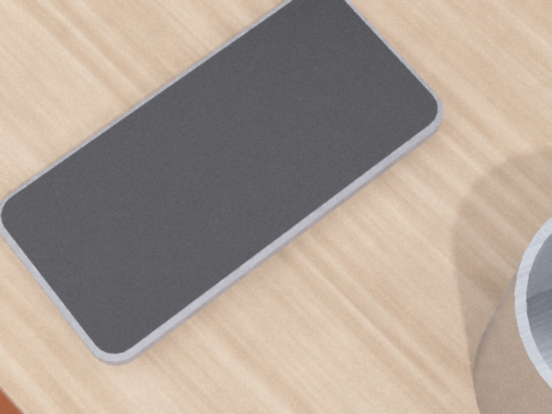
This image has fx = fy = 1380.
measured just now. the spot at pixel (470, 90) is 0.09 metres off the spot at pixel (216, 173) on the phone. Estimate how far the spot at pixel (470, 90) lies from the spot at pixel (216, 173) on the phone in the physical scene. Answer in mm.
The segment joining the spot at pixel (216, 173) on the phone and the spot at pixel (470, 90) has a length of 90mm.
